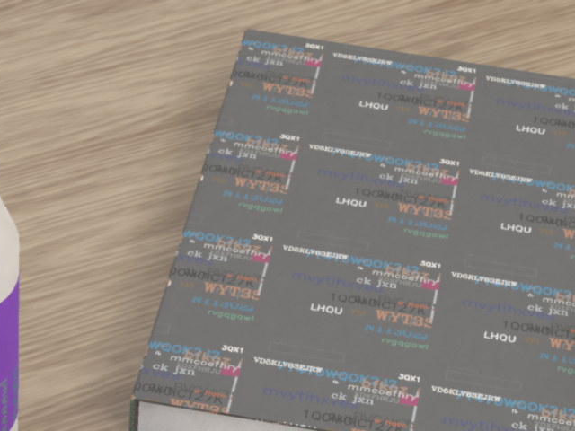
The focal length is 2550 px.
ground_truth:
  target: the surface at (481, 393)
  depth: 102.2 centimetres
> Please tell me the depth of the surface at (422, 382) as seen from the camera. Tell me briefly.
102.5 centimetres from the camera.
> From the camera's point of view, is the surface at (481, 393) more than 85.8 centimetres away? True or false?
true
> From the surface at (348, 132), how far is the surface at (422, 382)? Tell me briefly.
16.5 centimetres
